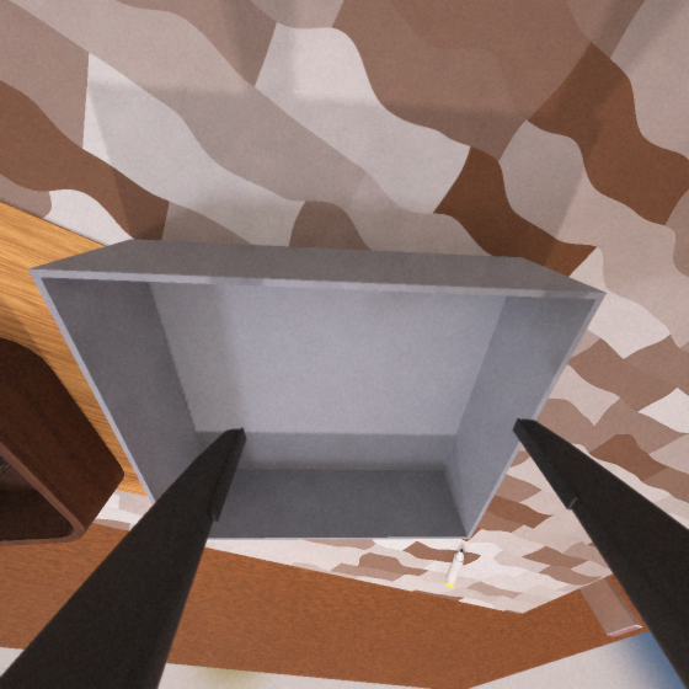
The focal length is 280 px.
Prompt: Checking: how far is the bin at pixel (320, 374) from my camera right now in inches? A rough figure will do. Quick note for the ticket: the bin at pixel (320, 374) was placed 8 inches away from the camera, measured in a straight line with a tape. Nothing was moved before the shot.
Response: The answer is 8 inches.

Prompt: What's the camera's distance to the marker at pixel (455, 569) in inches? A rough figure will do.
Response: It's 14 inches away.

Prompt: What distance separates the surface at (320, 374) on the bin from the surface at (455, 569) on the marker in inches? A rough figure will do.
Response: I get 14 inches.

